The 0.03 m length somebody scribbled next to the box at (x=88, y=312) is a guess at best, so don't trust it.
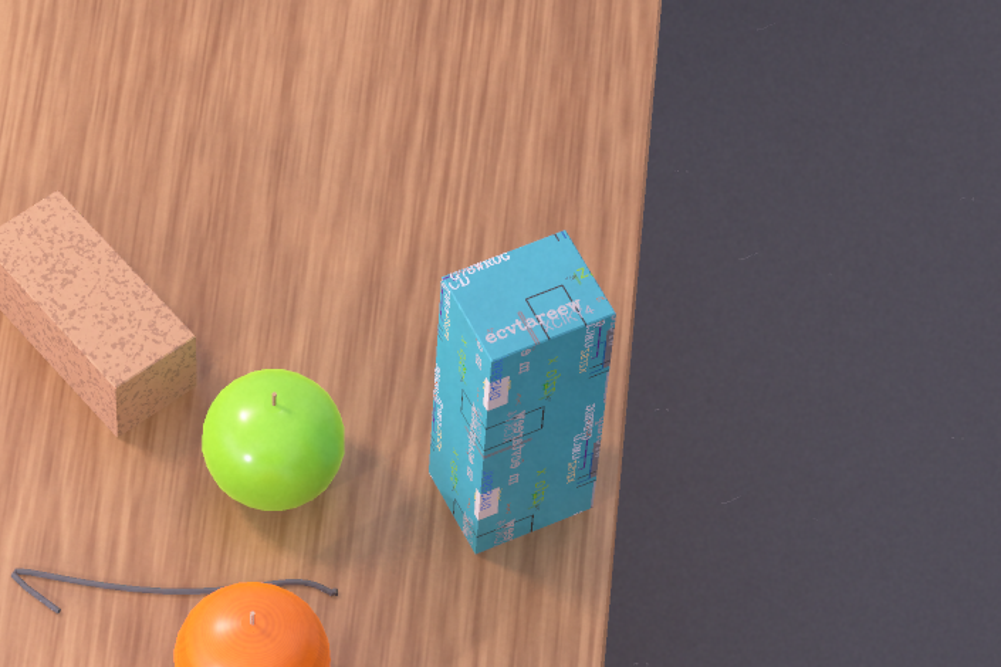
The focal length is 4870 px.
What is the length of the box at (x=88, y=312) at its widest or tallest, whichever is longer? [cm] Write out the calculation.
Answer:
Depth: about 273.3 cm
Endpoints: (6, 223), (170, 402)
Size in pixels = sqrt((170 - 6)^2 + (402 - 223)^2) = 243 px
Real size = depth * size in pixels / focal length = 273.3 * 243 / 4870 = 13.6 cm
